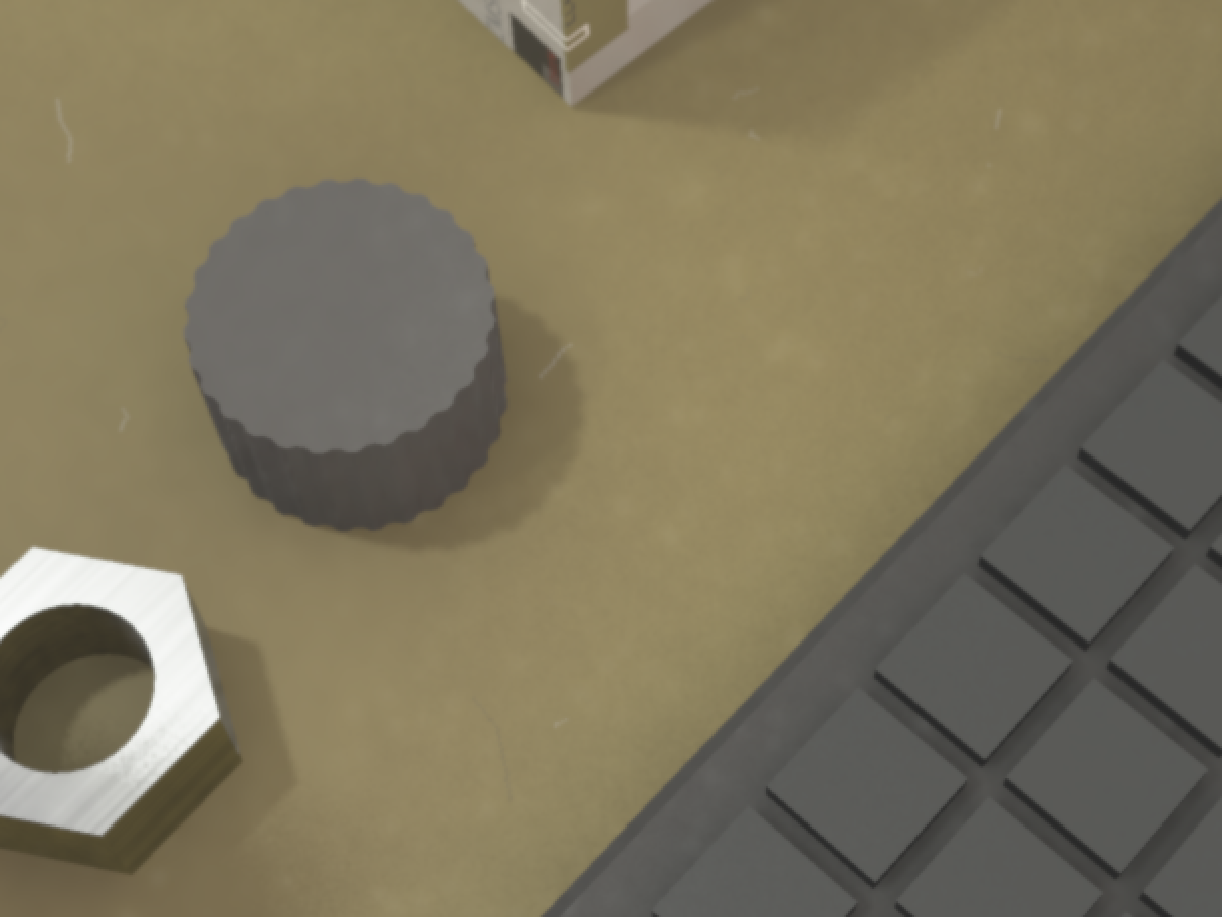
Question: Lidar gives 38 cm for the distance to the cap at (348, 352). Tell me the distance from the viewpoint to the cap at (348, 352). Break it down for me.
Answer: Depth ≈ 38.0 cm (from the question)
Answer: 38.0 cm
